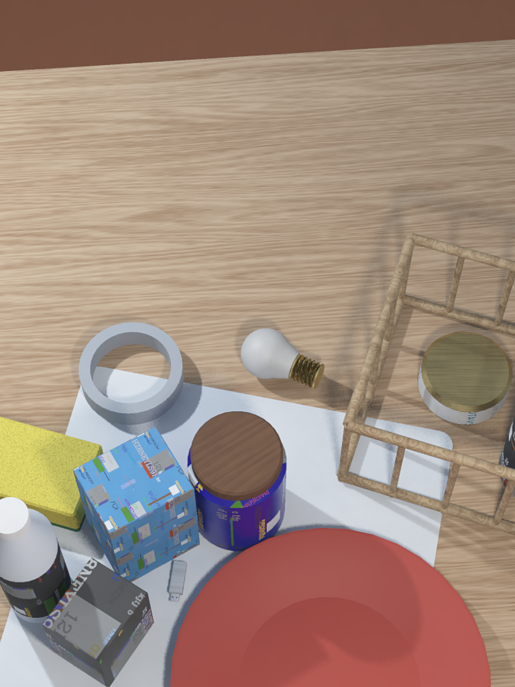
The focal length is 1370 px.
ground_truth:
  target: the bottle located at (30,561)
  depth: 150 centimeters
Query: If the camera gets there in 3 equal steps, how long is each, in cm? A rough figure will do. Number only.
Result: 50
